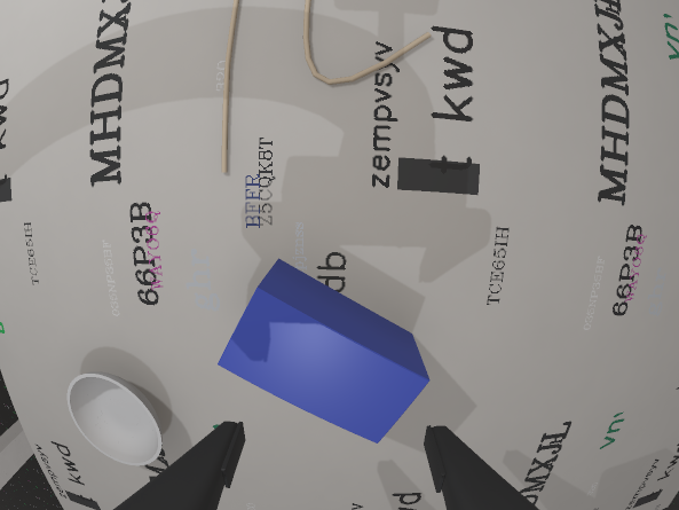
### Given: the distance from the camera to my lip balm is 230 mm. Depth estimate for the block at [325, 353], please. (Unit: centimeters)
17.5

